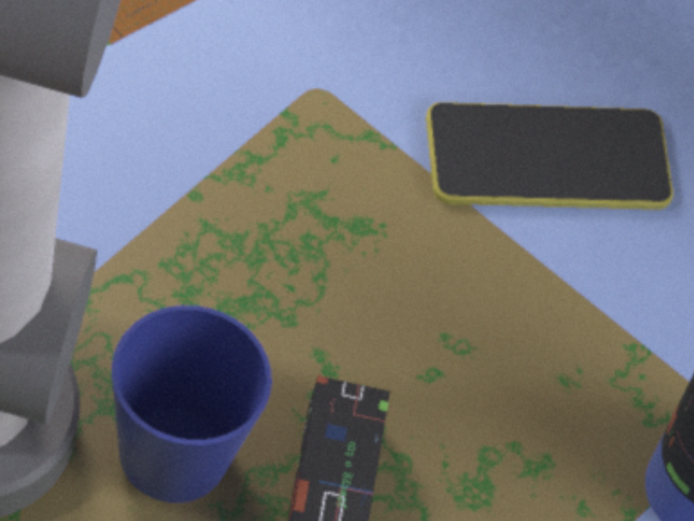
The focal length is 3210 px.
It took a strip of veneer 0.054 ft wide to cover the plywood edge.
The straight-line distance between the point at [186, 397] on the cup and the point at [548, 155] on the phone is 1 ft.
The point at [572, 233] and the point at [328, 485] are 0.9 ft apart.
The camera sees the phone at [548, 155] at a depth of 6.6 ft.
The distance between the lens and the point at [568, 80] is 6.8 ft.
